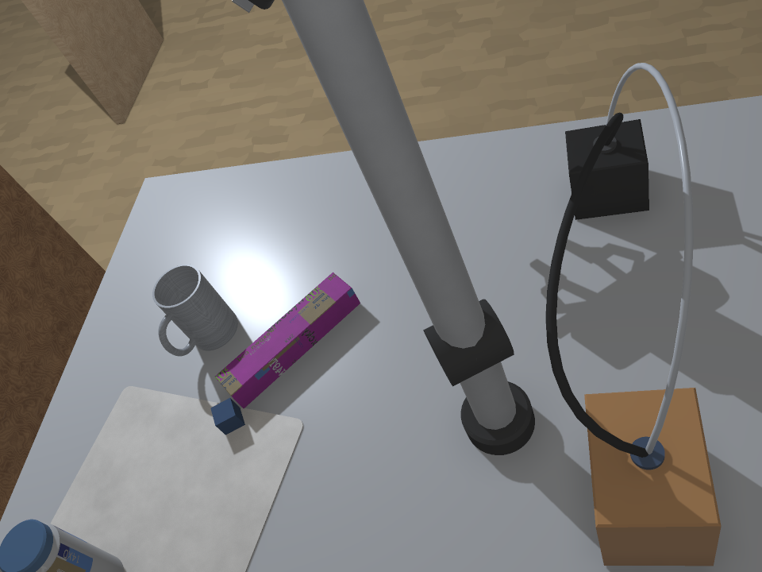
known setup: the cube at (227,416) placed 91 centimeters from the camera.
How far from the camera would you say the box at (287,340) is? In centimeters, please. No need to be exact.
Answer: 94 centimeters.
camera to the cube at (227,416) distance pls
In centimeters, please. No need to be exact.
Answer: 91 centimeters.
